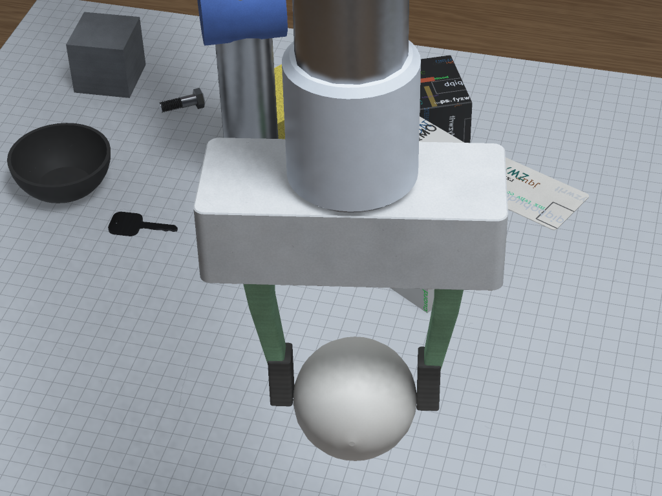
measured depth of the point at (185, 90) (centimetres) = 134.2
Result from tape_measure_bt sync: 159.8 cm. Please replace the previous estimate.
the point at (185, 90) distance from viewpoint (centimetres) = 159.8
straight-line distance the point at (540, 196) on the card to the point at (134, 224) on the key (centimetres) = 39.1
